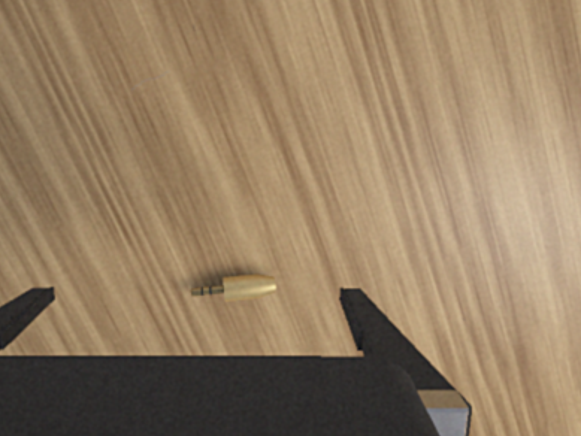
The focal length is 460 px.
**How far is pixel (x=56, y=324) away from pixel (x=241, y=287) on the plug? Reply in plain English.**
I get 8.2 centimetres.

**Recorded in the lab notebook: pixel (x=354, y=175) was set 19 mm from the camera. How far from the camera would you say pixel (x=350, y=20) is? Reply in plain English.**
I'd say 17.5 centimetres.

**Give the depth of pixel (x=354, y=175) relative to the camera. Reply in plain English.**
That 19 mm doesn't fit this picture. I'd estimate 19.2 centimetres.

